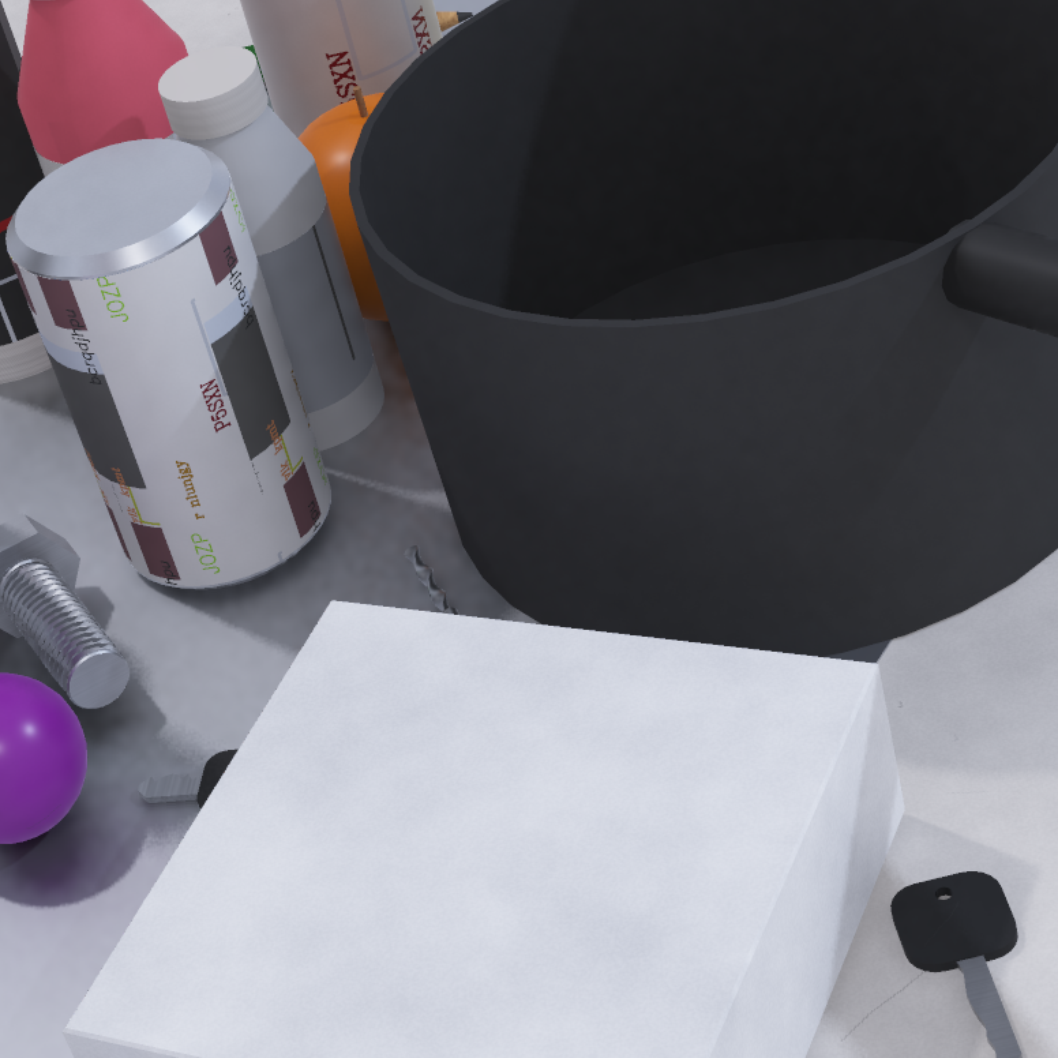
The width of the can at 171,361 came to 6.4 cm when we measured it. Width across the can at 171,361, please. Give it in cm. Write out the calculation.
Physical span ≈ 6.4 cm (your figure)
So the width is 6.4 cm.
